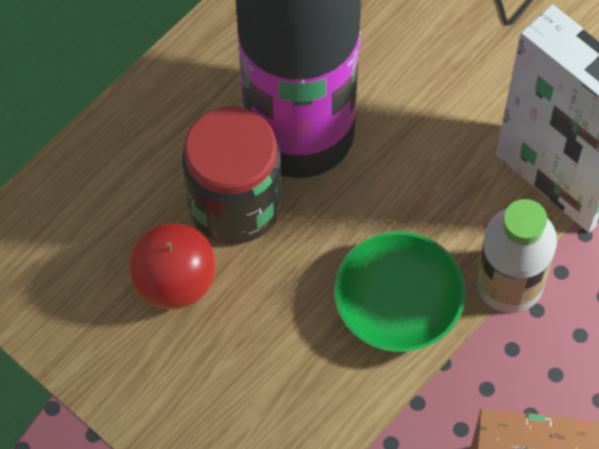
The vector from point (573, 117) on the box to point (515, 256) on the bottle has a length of 0.11 meters.
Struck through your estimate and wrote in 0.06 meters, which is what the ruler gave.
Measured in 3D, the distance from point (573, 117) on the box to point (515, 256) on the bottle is 0.06 meters.
